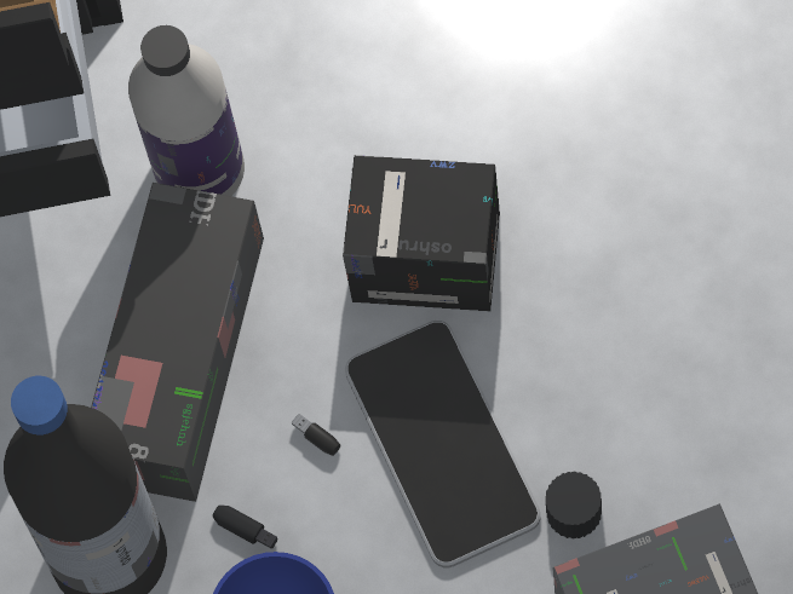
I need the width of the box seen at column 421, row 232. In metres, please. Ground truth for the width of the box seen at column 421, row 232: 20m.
About 0.1m, going by the photo. Is 20m a typo?

